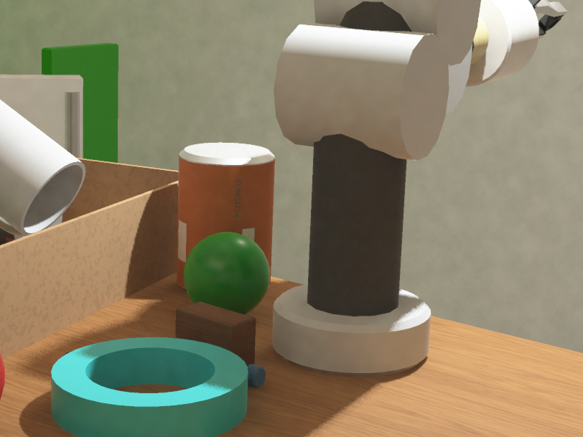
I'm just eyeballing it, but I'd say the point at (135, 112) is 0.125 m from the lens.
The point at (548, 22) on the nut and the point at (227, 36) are 2.629 m apart.
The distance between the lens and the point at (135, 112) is 3.951 m.
